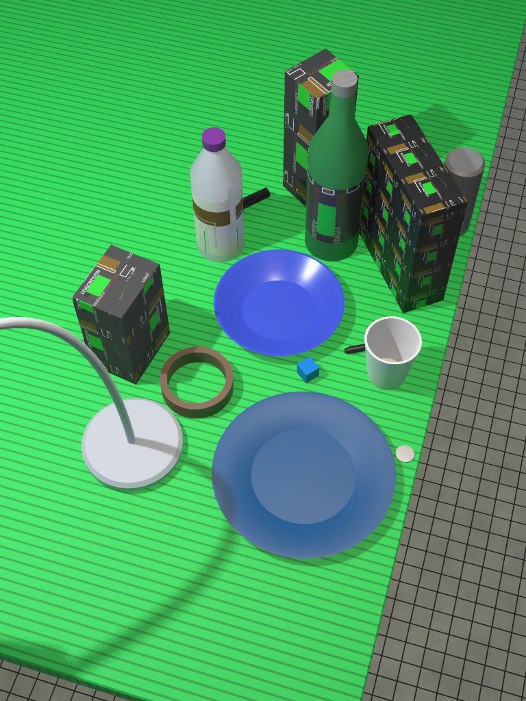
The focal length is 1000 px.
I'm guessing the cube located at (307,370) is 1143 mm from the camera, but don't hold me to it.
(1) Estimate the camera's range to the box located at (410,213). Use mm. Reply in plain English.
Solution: The box located at (410,213) sits 1223 mm from the camera.
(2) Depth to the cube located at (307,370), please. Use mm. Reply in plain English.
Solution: Relative to the camera, the cube located at (307,370) sits at a depth of 1290 mm.
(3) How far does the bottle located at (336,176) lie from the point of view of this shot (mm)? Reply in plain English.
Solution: The scene depth at the bottle located at (336,176) is 1264 mm.
